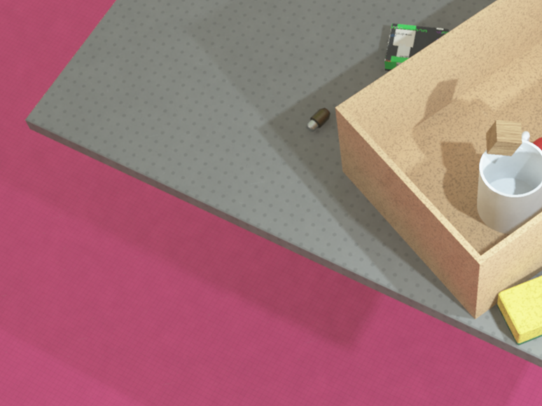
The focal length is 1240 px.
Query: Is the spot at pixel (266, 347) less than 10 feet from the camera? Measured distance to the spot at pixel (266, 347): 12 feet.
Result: no
